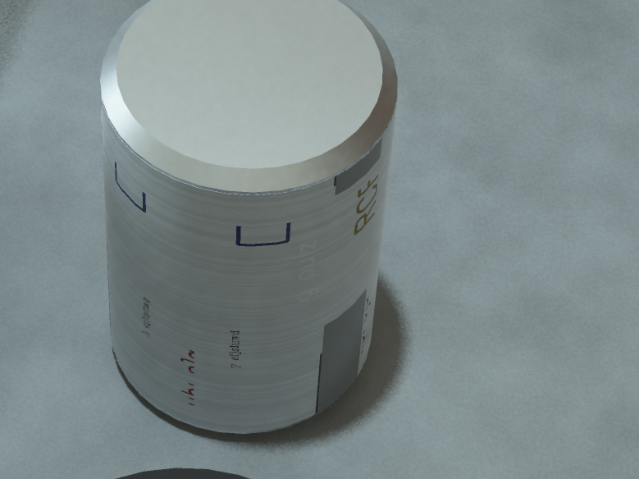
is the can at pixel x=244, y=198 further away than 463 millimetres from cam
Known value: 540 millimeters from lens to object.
Yep
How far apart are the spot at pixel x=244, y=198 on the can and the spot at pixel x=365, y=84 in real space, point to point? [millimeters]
44 millimetres
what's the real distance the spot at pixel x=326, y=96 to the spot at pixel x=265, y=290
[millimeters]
52 millimetres
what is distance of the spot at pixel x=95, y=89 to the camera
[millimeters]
700 millimetres
